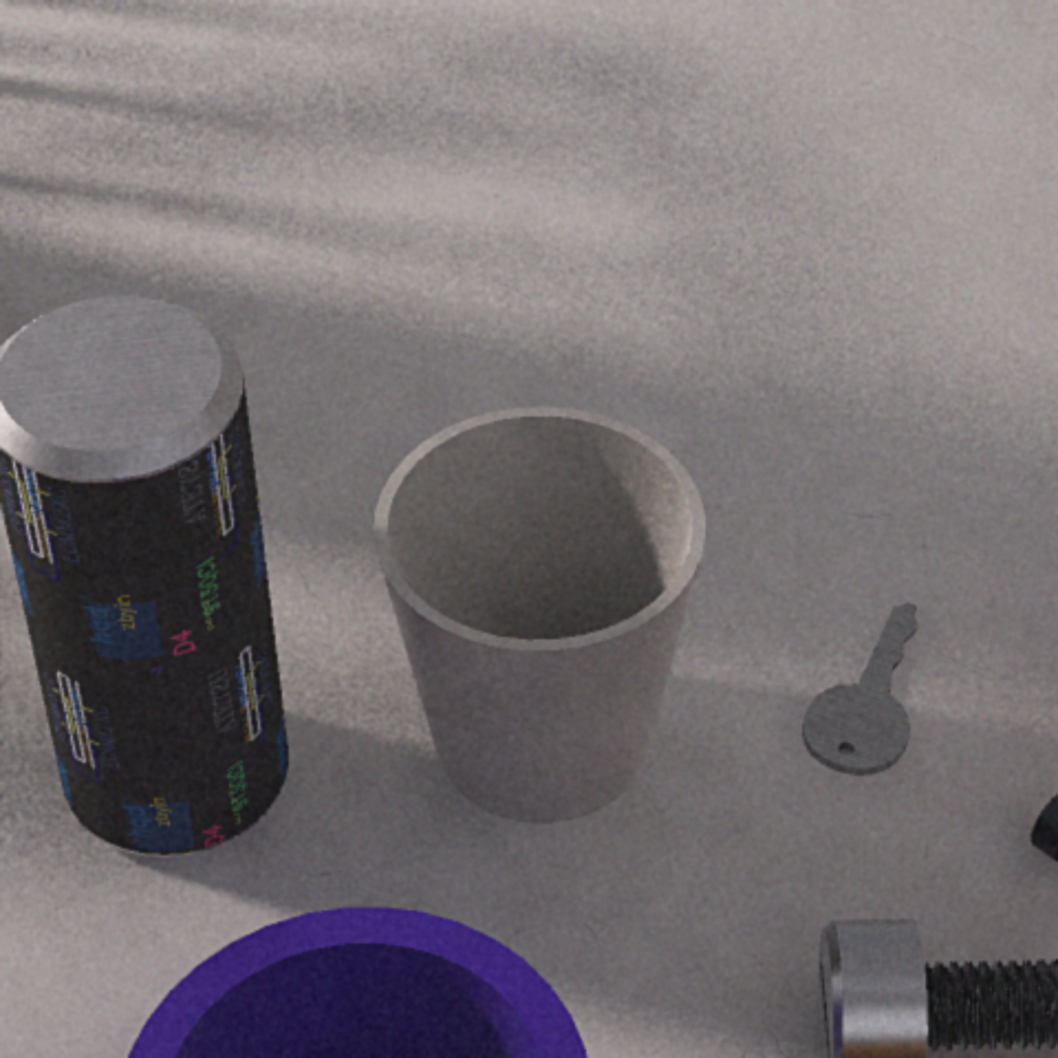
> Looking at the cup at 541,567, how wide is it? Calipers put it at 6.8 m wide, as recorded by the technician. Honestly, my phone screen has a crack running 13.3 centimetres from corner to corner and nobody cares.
About 6.8 centimetres, going by the photo. Is 6.8 m a typo?
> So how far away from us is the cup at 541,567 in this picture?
68 centimetres
